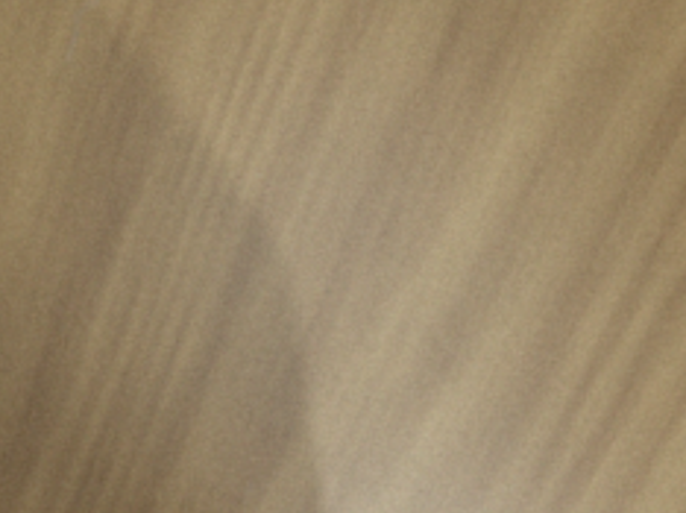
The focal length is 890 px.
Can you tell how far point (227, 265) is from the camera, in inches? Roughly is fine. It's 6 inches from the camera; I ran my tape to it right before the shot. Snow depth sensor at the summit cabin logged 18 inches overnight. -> 6 inches
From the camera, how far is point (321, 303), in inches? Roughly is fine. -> 6 inches
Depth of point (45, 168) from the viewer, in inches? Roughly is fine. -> 6 inches
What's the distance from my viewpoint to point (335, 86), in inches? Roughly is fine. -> 6 inches
